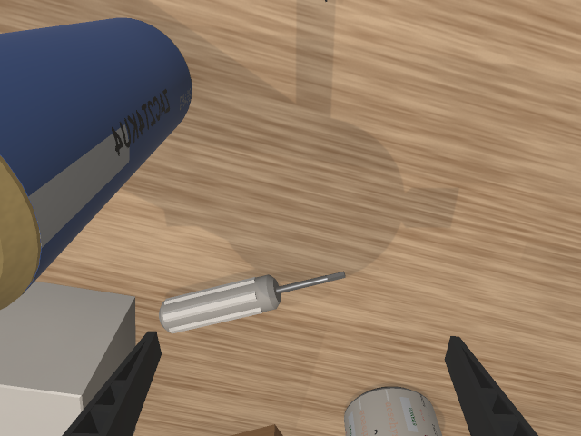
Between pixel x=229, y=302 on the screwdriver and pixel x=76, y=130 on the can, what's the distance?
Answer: 6 inches
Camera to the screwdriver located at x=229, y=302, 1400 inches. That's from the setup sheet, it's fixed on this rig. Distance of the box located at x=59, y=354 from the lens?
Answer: 8.1 inches
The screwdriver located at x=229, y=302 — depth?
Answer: I think there's been a mix-up: it looks like 8.9 inches, not 1400 inches.
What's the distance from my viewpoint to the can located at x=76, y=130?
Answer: 3.6 inches
